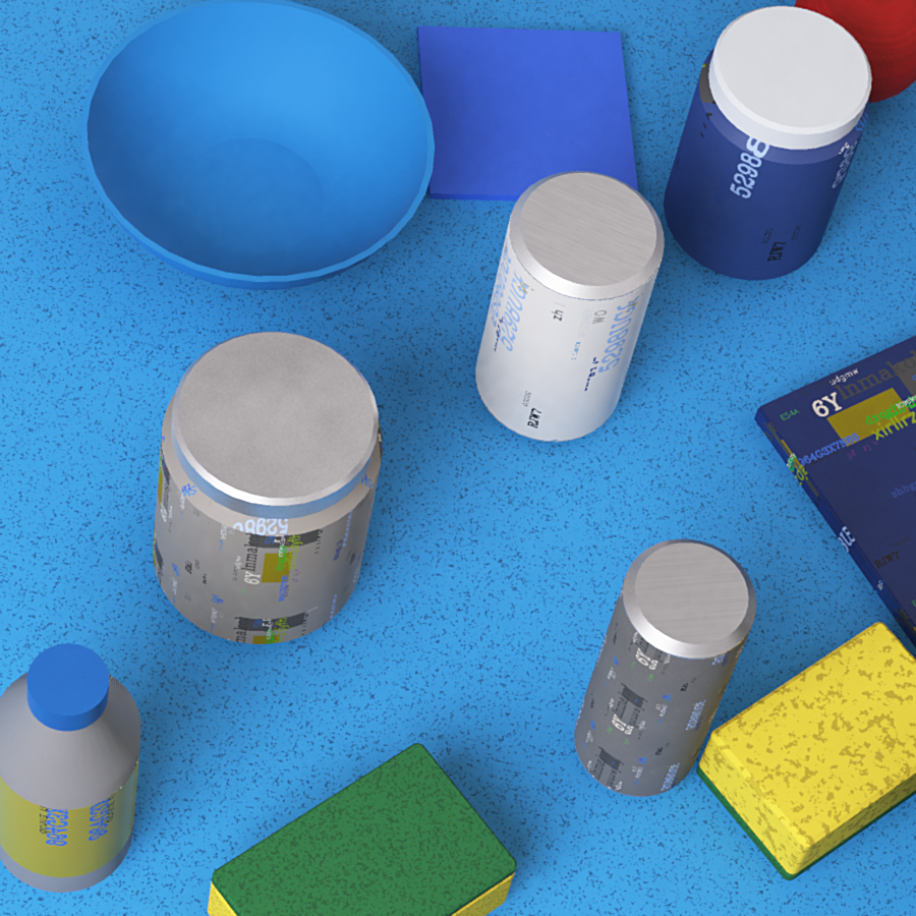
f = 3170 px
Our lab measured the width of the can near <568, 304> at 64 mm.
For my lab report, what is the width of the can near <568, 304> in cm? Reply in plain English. You said it's 6.4 cm.
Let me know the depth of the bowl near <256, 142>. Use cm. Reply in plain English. Depth: 146.7 cm.
